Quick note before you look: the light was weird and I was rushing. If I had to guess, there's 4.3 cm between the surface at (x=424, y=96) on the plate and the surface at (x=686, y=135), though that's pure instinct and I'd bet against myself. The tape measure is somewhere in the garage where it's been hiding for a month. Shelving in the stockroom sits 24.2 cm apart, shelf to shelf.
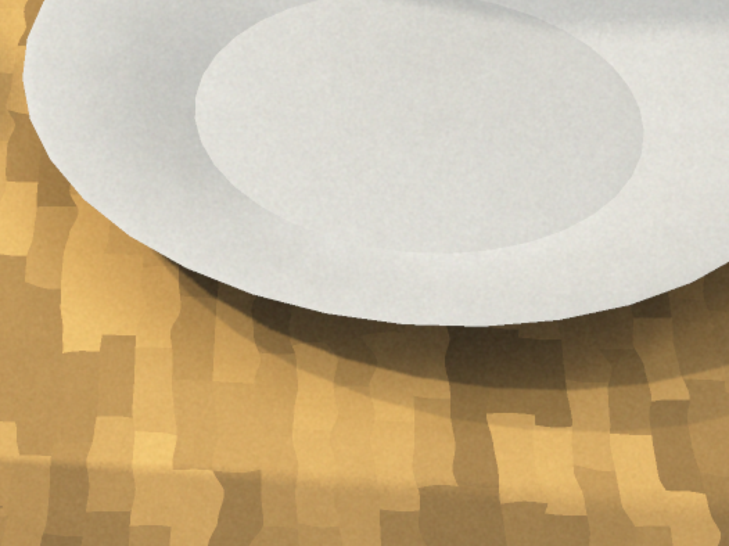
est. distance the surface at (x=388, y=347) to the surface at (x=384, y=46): 11.1 cm
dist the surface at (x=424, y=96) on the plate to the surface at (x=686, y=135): 6.4 cm
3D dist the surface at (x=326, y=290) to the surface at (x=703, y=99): 12.4 cm
